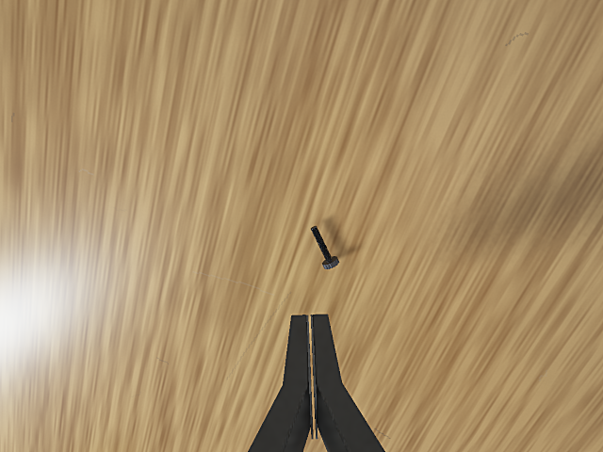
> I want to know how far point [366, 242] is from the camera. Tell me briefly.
Point [366, 242] has a depth from the camera of 150 mm.
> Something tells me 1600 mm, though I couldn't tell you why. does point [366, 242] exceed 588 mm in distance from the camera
nope
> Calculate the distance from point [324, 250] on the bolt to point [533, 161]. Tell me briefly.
The Euclidean distance from point [324, 250] on the bolt to point [533, 161] measures 86 mm.
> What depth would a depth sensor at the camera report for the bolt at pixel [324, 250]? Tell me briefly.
The bolt at pixel [324, 250] is at a depth of 148 mm.
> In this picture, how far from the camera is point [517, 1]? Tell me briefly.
The camera sees point [517, 1] at a depth of 117 mm.
